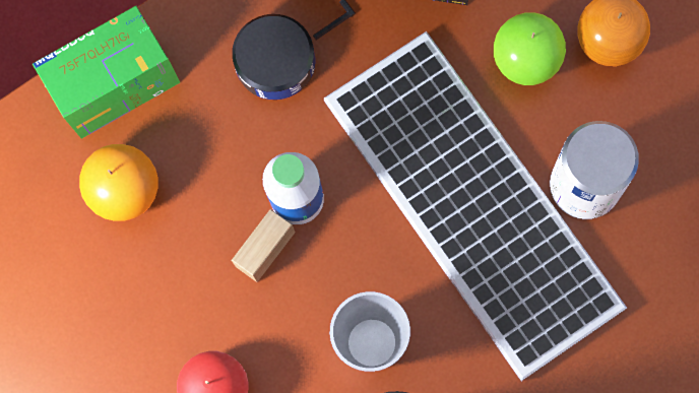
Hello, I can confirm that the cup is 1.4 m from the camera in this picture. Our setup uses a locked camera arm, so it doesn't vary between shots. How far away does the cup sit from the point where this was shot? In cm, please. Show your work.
Depth ≈ 140.0 cm (as stated)
No estimate is needed, so the answer is 140.0 cm.
